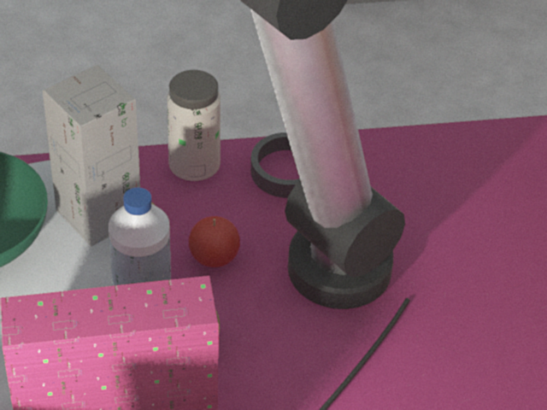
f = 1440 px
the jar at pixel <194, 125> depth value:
5.6ft
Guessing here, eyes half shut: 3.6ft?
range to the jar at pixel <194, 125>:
5.6ft
